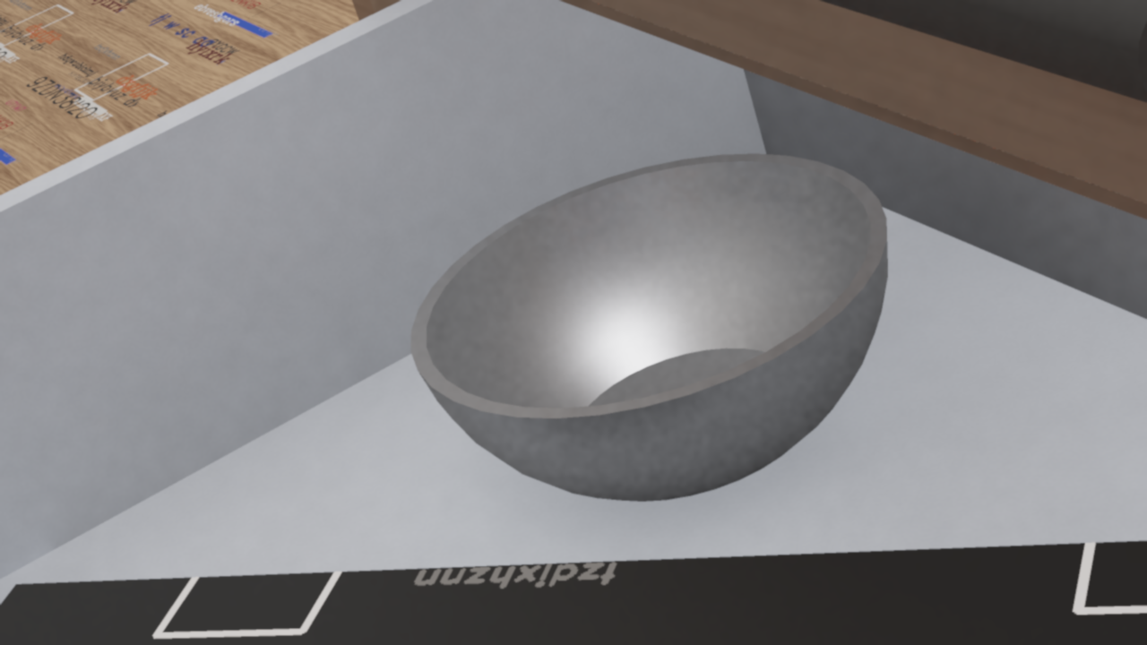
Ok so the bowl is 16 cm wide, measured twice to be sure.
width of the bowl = 16 cm
